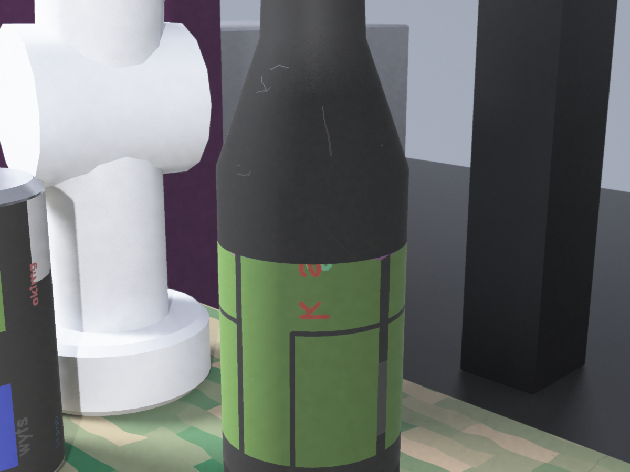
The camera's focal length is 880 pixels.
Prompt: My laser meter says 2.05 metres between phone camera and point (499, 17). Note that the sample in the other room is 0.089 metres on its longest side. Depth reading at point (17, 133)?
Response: 0.374 metres

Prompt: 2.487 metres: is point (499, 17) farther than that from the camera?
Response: nope

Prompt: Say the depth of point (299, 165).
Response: 0.231 metres

